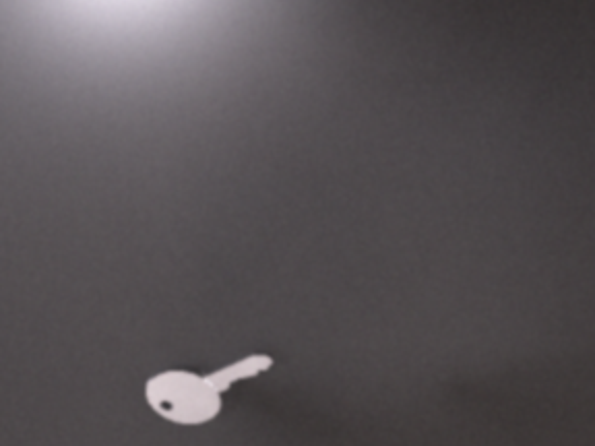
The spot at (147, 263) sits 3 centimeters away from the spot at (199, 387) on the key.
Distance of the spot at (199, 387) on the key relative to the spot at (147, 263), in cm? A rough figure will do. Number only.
3
